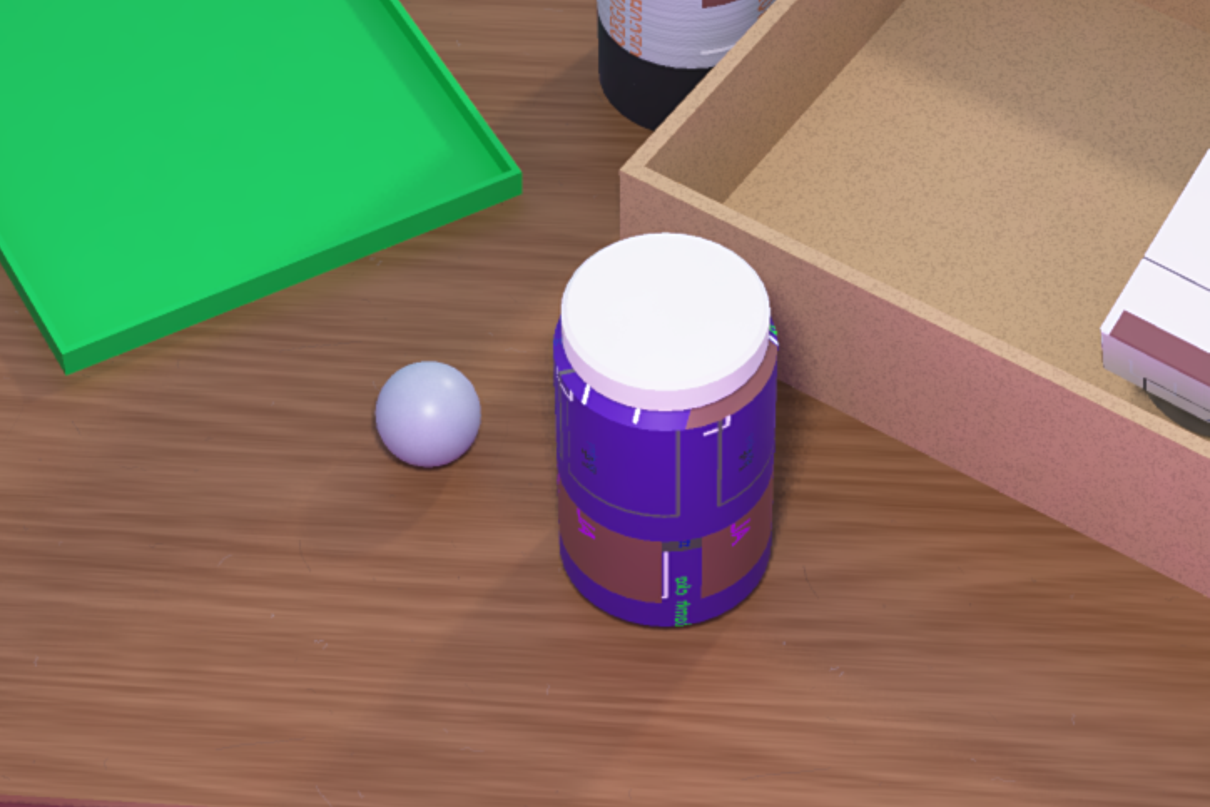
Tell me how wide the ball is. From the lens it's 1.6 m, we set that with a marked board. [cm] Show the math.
Depth: about 160.0 cm (from the question)
Endpoints: (376, 413), (480, 413)
Apparent span = 480 - 376 = 104 px
Focal length: about 4040 px
Real span = depth * apparent span / focal length = 160.0 * 104 / 4040 = 4.1 cm
